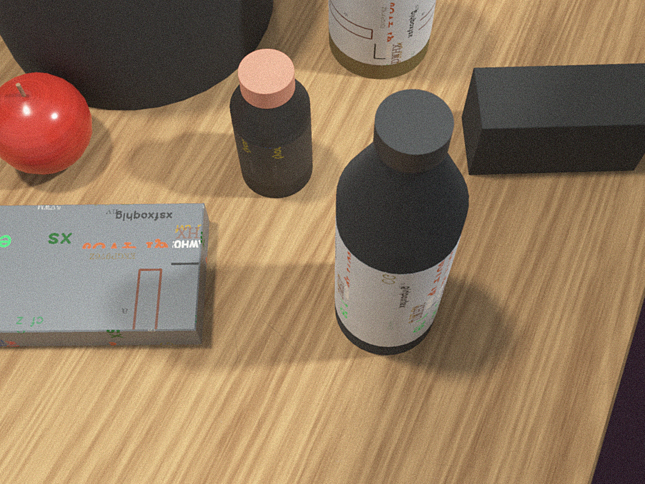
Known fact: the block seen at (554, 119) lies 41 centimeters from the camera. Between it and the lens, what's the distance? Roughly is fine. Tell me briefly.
Depth: 41 centimeters.

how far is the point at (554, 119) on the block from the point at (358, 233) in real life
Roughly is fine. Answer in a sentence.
It comes to 16 centimeters.

